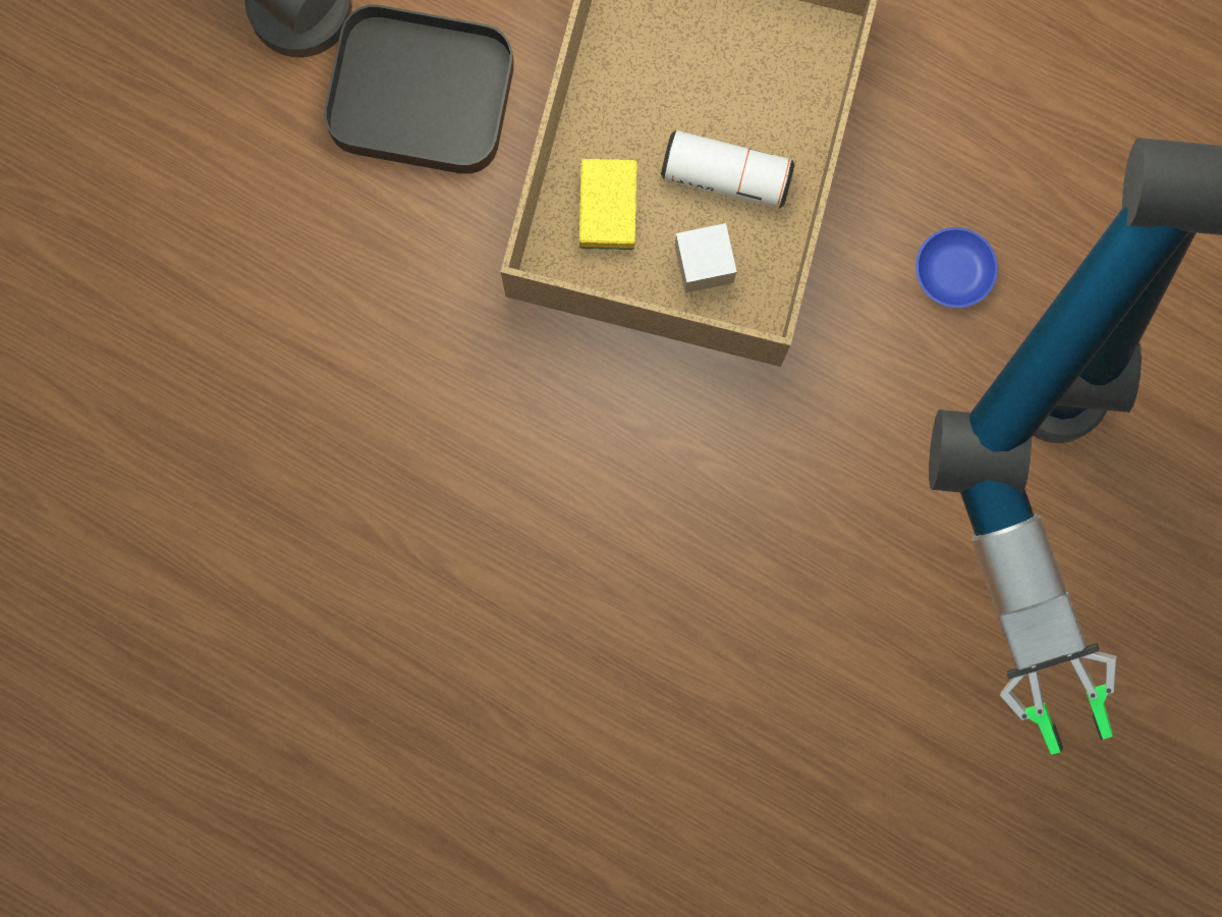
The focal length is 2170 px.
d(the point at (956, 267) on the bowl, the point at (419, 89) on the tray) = 0.6m
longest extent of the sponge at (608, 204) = 0.1m
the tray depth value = 2.3m
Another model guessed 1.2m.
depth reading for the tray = 2.3m
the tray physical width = 0.2m
